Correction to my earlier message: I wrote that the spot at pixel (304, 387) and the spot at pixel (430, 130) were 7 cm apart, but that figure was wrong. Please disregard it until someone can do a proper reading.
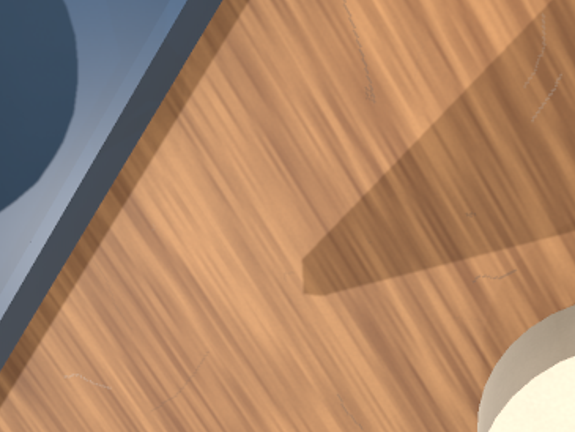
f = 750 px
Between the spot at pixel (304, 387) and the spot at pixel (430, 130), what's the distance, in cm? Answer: The spot at pixel (304, 387) and the spot at pixel (430, 130) are 5.9 cm apart.
